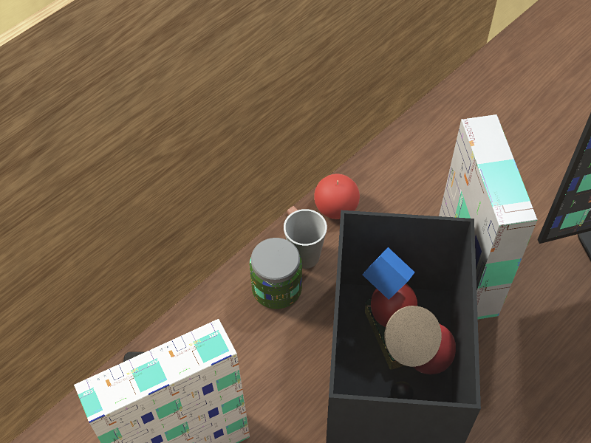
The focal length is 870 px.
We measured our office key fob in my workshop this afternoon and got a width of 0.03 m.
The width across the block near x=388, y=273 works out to 0.06 m.
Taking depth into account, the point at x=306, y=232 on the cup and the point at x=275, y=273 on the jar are 0.15 m apart.
